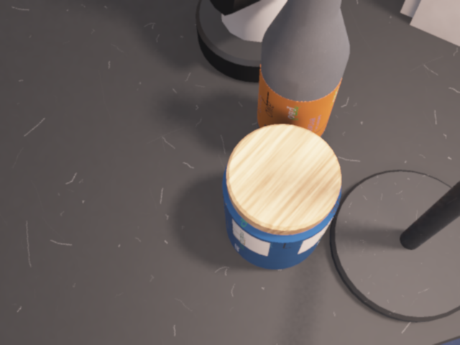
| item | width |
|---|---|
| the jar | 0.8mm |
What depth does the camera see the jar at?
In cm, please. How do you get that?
0.8mm can't be right, so I'll go by the picture.
Physical size ≈ 7.8 cm
Edge pixels: (223, 196), (340, 196)
Apparent size = 340 - 223 = 117 px
Focal length ≈ 500 px
Distance from the camera = focal length × physical size / apparent size = 500 × 7.8 / 117 = 33.3 cm
